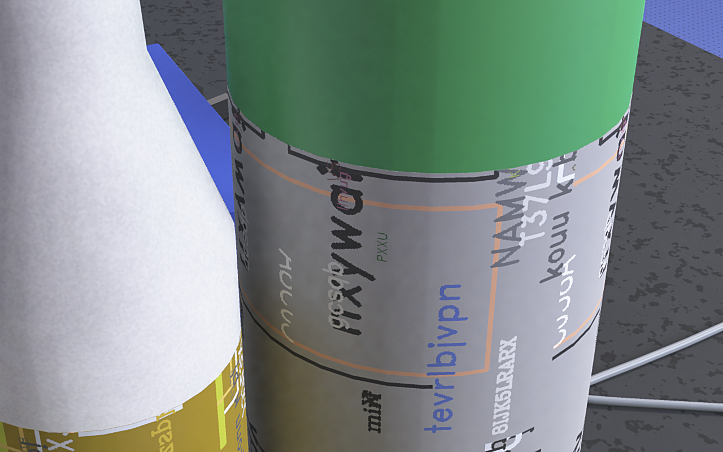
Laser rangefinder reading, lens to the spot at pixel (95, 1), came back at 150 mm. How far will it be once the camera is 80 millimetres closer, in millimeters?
70 millimetres
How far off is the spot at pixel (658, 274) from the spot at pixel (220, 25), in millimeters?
243 millimetres
